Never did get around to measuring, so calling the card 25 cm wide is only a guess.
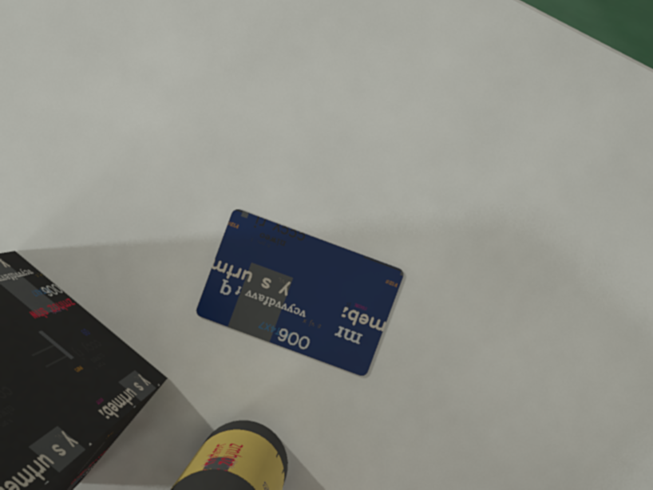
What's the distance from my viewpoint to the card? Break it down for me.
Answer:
Actual size ≈ 5.3 cm
Opposite edges: (280, 345), (319, 239)
Apparent size = √((319 − 280)² + (345 − 239)²) = 113 px
Focal length ≈ 760 px
Depth = focal length × actual size ÷ apparent size = 760 × 5.3 ÷ 113 = 35.6 cm
